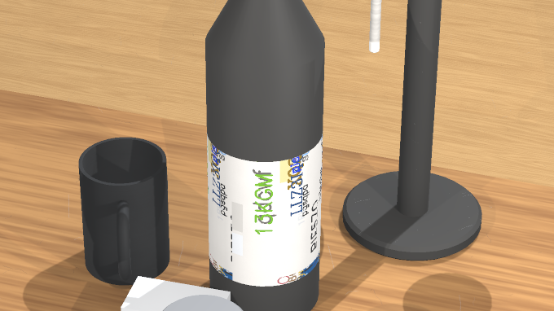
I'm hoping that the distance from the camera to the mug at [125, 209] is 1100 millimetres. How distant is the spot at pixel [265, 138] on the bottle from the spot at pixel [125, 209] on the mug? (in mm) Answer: 146 millimetres
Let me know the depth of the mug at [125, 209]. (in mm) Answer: 1250 millimetres
